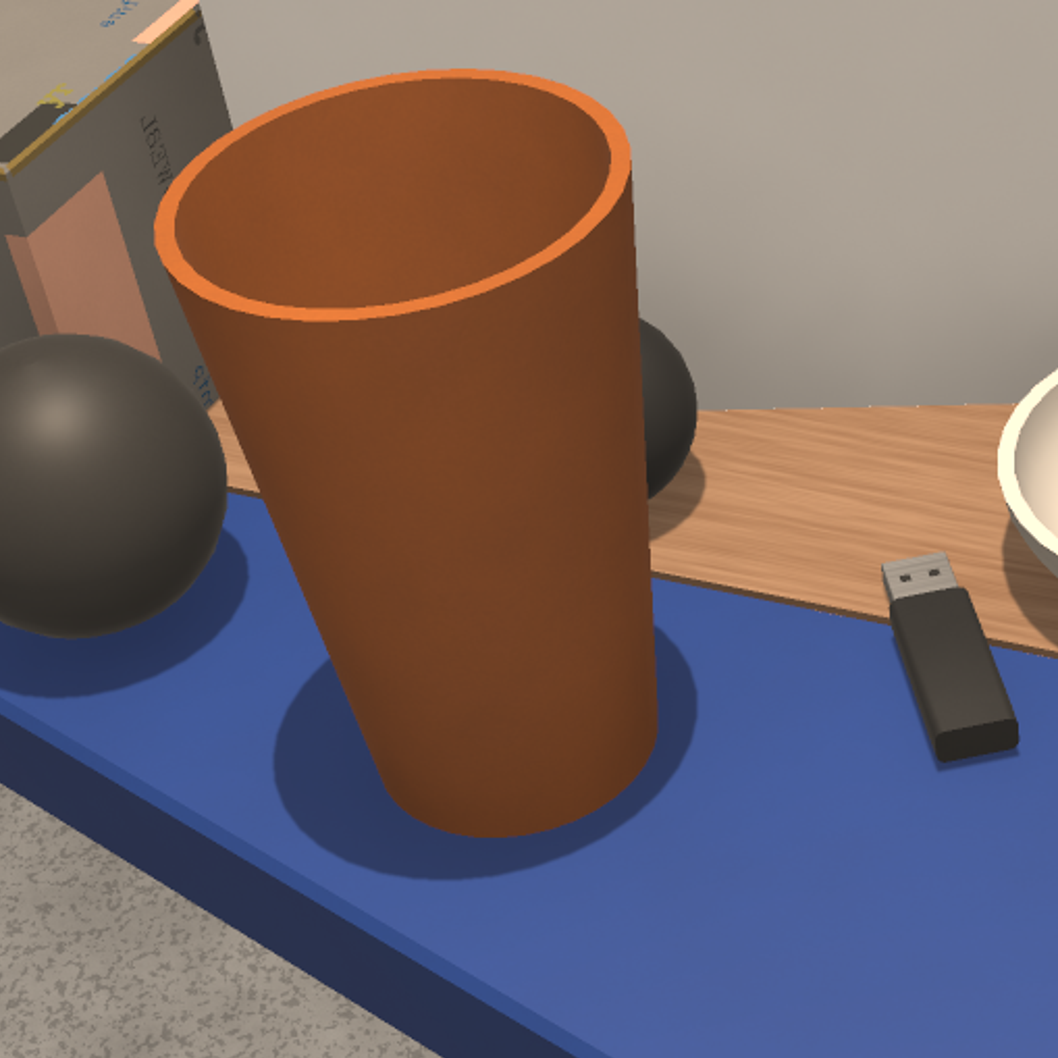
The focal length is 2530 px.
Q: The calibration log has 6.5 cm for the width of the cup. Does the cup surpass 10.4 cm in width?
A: no
